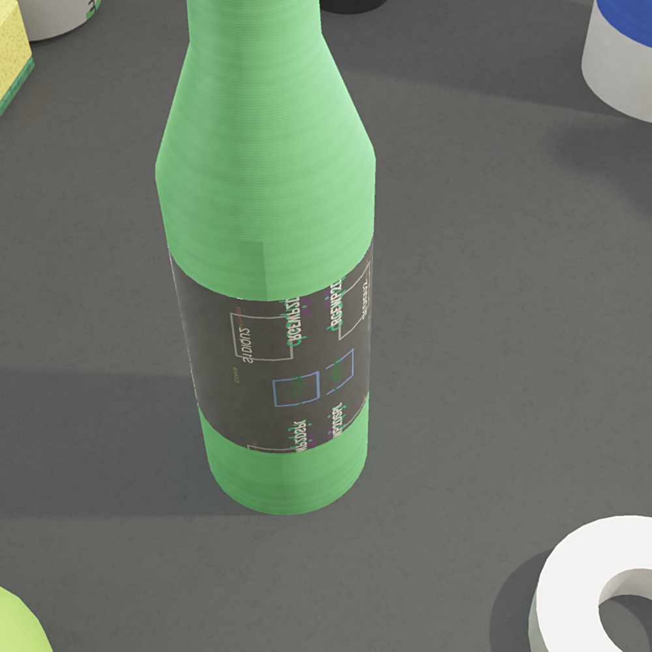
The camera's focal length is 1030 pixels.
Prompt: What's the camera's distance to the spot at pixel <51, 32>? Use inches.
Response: Approx. 21.5 inches.

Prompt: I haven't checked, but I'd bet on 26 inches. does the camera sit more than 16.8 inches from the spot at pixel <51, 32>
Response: Yes.

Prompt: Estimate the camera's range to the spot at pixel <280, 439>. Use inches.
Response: Approx. 13 inches.

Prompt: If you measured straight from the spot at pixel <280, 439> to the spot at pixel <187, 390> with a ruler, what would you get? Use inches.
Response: Approx. 3.3 inches.

